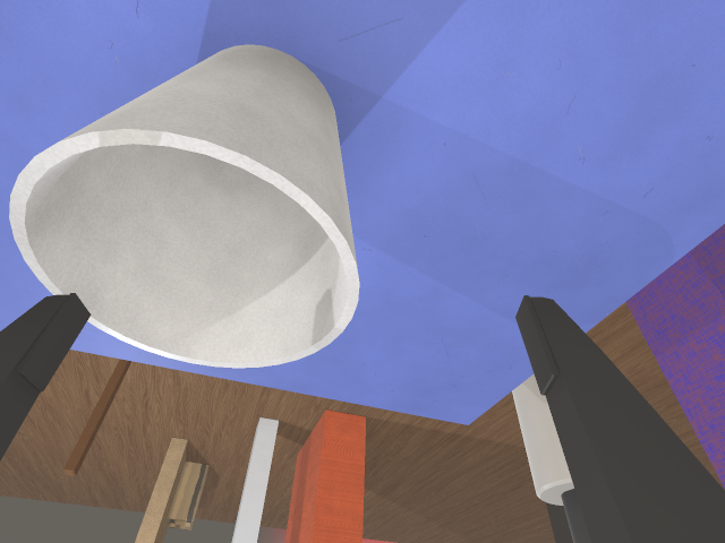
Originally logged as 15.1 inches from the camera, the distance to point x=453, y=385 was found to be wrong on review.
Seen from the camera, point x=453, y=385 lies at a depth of 12.1 inches.
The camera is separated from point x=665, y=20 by 5.3 inches.
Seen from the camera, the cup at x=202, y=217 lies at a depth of 6.2 inches.
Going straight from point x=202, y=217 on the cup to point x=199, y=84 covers 2.6 inches.
